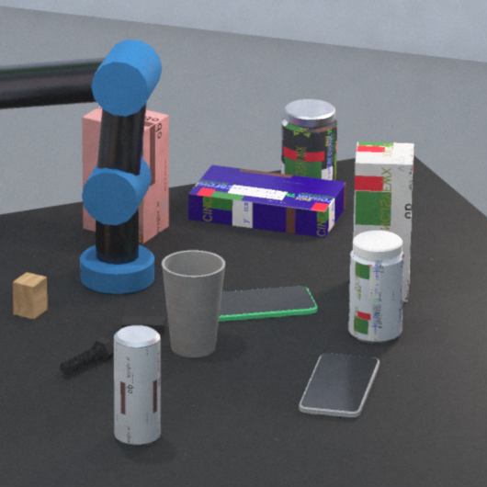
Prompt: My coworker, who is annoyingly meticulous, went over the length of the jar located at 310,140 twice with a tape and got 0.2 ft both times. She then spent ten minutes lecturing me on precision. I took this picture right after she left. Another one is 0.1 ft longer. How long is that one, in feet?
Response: That would be 0.3 ft.

